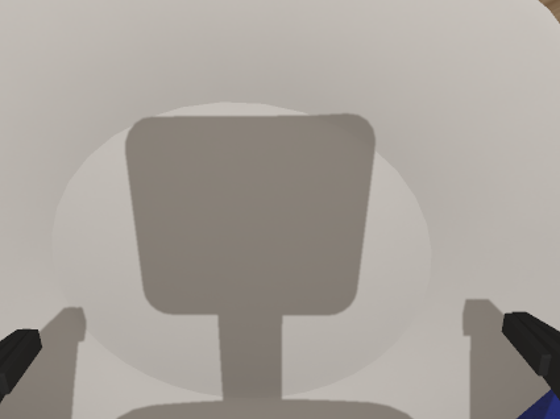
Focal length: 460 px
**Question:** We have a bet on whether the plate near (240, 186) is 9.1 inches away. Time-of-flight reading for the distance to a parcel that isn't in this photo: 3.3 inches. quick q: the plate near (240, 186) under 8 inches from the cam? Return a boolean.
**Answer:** True

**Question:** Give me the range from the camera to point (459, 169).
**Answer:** 4.1 inches from the camera.

